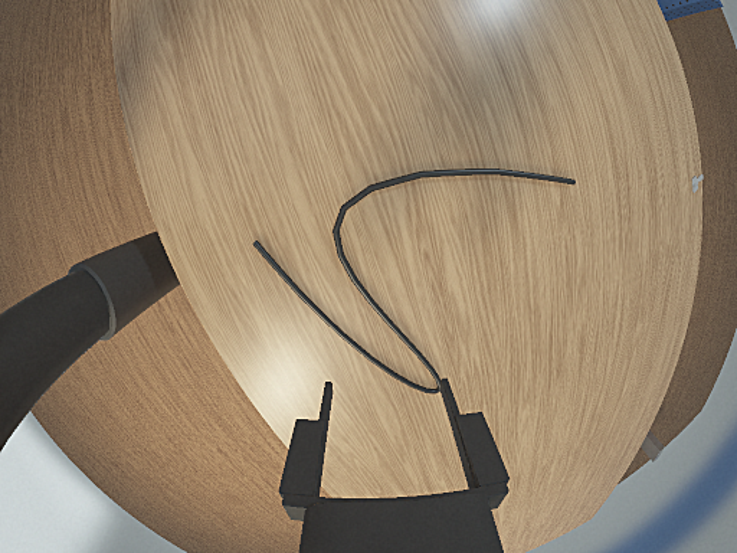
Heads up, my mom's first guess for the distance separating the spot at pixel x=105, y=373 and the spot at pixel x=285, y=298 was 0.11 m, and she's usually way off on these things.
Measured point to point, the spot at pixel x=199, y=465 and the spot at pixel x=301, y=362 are 2.024 m apart.
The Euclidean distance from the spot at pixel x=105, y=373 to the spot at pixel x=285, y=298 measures 1.891 m.
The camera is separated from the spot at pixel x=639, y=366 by 0.295 m.
